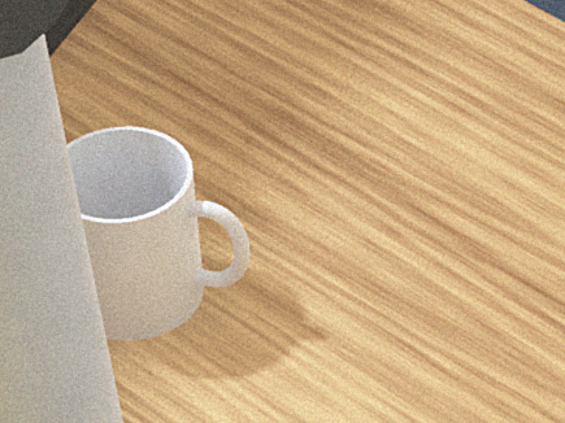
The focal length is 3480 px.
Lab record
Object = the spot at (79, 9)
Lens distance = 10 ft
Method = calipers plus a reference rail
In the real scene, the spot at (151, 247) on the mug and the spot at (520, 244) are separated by 1 ft, point to point.
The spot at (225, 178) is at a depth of 9 ft.
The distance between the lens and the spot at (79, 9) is 10 ft.
